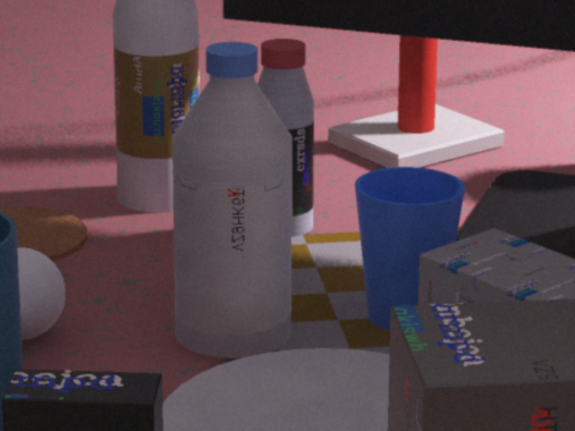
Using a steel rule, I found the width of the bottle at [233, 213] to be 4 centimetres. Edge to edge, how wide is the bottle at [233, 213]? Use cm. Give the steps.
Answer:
Real size ≈ 4.0 cm (from the question)
No estimate is needed, so the answer is 4.0 cm.
